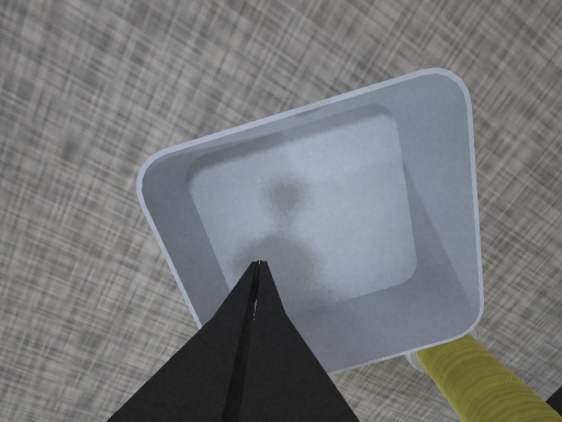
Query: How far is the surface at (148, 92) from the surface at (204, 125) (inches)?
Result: around 2.2 inches
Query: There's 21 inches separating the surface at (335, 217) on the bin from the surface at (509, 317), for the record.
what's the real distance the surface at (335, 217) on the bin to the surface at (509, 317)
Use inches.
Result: 21 inches
